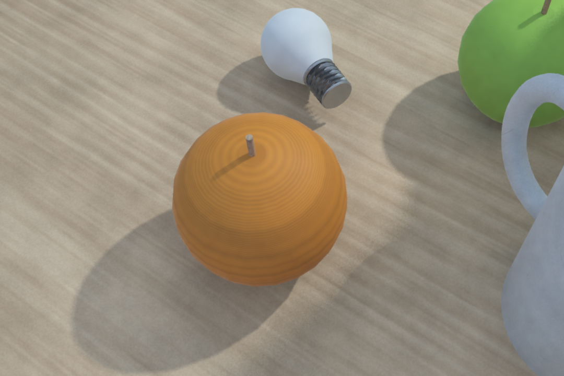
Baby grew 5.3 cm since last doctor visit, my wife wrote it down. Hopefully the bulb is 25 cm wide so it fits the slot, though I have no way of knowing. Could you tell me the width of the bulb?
3 cm
